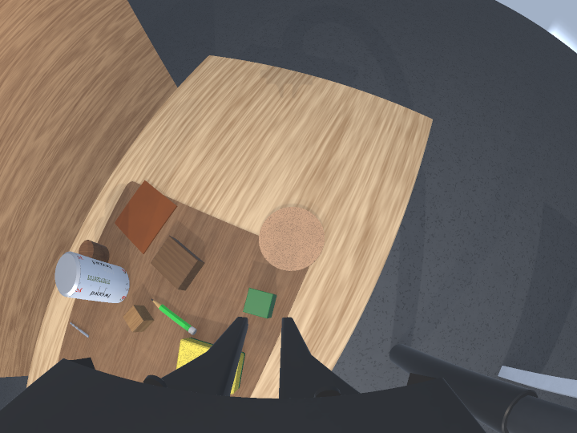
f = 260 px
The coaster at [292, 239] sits 37.5 centimeters from the camera.
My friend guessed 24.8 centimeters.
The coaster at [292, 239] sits 37.5 centimeters from the camera.
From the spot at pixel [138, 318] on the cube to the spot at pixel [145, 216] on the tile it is 17.9 centimeters.
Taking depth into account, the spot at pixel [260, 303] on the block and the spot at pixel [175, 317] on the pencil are 14 centimeters apart.
